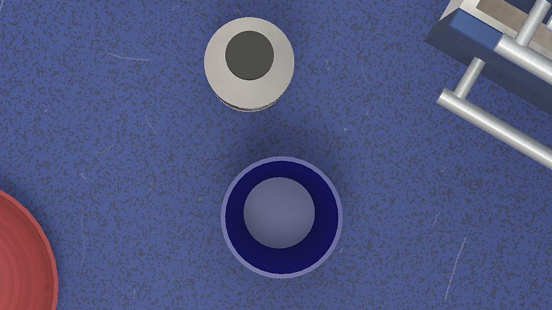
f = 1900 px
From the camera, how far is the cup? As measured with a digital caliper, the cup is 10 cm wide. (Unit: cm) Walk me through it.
Real size ≈ 10.0 cm (your figure)
Opposite edges: (238, 260), (324, 174)
Apparent size = √((324 - 238)² + (260 - 174)²) = 122 px
Depth = focal length × real size / apparent size = 1900 × 10.0 / 122 = 155.7 cm
